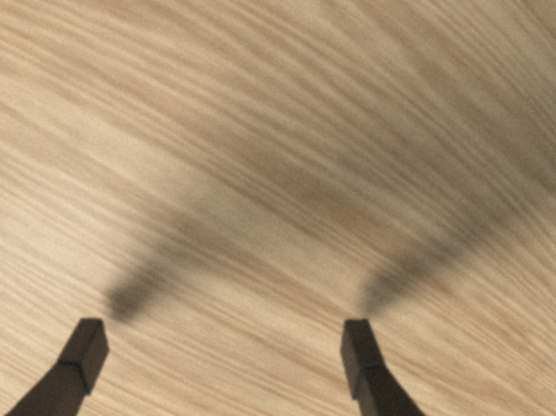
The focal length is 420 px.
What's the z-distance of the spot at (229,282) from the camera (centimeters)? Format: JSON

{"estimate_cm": 13.4}

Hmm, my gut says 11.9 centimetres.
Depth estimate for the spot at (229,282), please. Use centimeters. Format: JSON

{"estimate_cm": 13.4}

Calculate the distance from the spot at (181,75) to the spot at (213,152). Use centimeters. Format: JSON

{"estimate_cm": 2.4}

